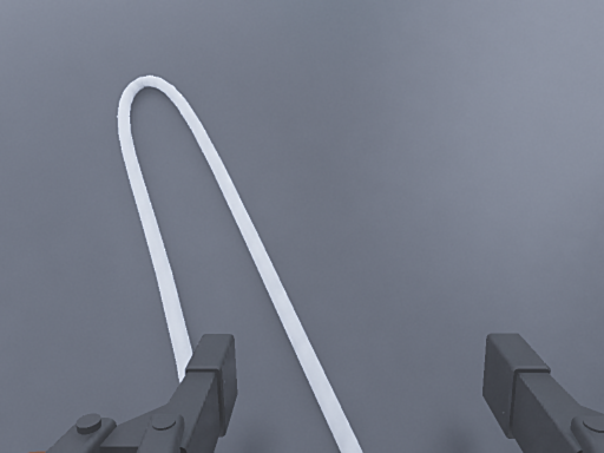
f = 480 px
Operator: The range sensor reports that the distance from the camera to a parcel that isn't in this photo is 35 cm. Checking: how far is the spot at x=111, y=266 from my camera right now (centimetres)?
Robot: 20.5 cm or so.
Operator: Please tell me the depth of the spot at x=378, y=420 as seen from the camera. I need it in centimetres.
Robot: Estimated at 15.8 cm.
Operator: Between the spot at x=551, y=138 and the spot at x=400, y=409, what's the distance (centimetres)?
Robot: The distance is about 16.1 cm.
